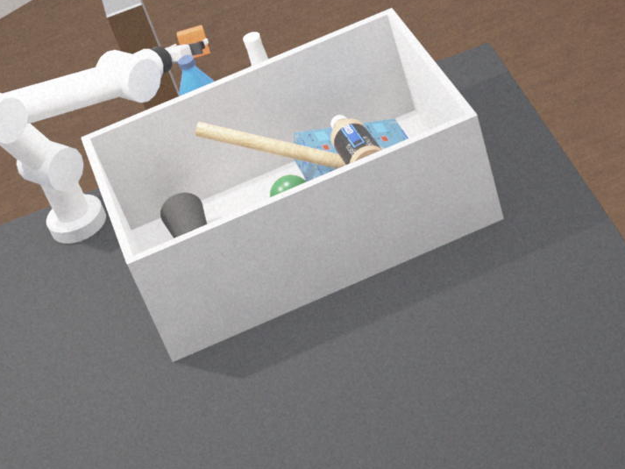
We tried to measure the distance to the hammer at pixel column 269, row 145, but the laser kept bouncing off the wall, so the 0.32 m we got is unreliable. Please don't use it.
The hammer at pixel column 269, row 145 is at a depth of 2.61 m.
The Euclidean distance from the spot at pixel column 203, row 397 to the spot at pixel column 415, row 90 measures 0.72 m.
